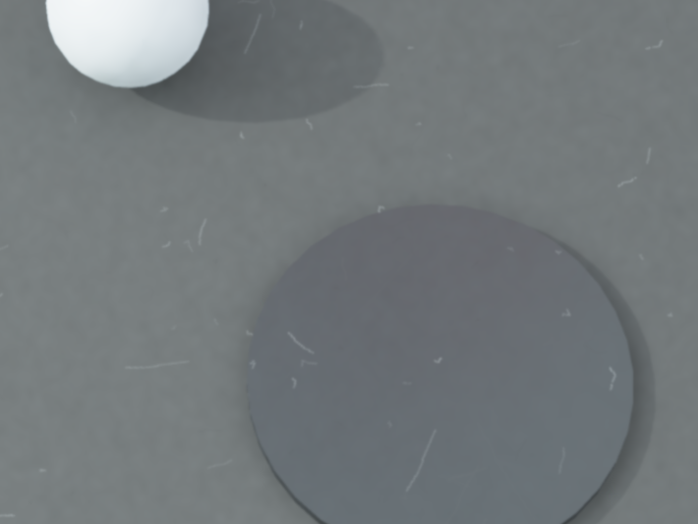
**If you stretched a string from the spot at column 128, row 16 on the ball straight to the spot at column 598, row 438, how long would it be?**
About 16.2 cm.

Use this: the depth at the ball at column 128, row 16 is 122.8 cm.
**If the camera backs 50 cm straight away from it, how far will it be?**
172.8 cm.

